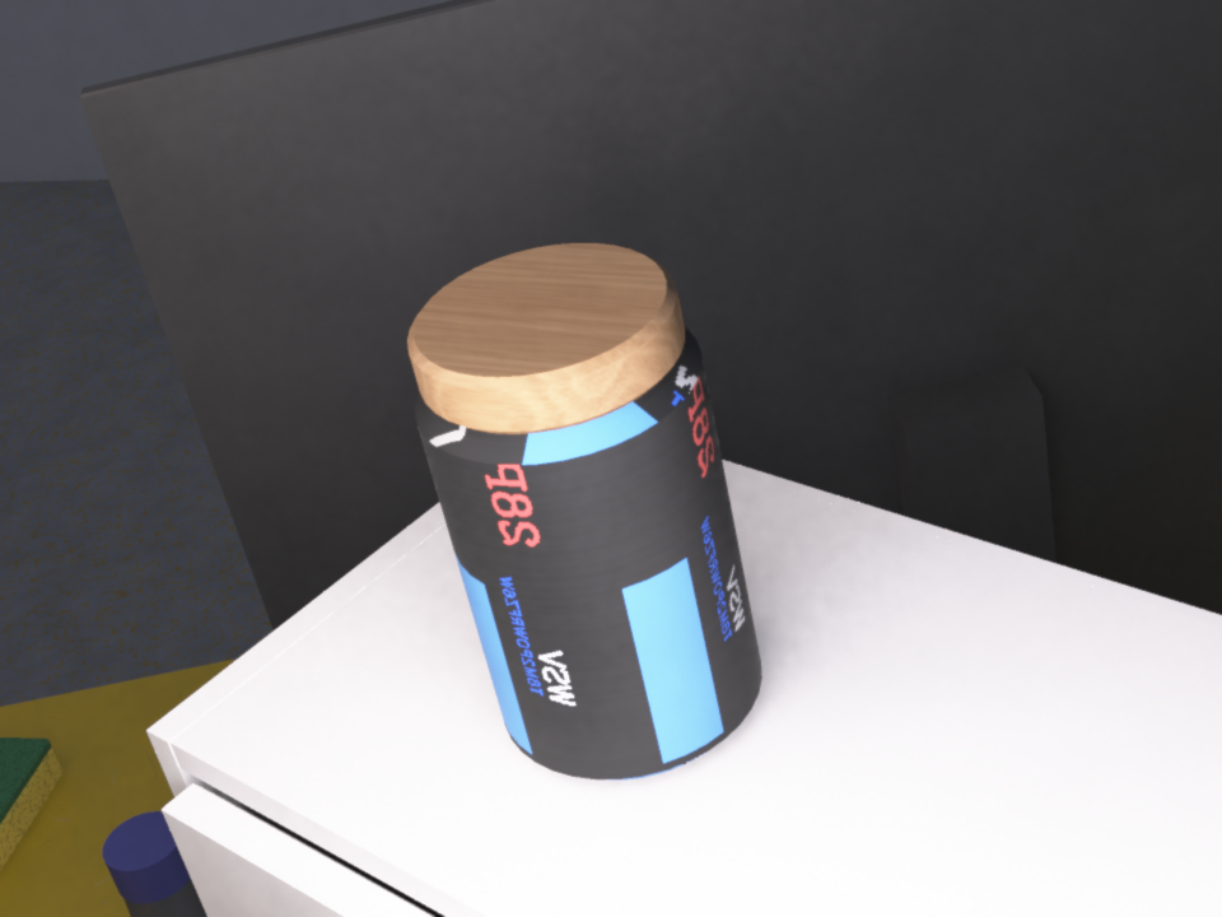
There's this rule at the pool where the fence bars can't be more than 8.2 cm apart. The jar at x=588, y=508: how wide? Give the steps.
Distance ≈ 47.0 cm
Endpoints: (454, 551), (725, 474)
Size in pixels = √((725 − 454)² + (551 − 474)²) = 282 px
Focal length ≈ 1990 px
True size = distance × size in pixels ÷ focal length = 47.0 × 282 ÷ 1990 = 6.7 cm
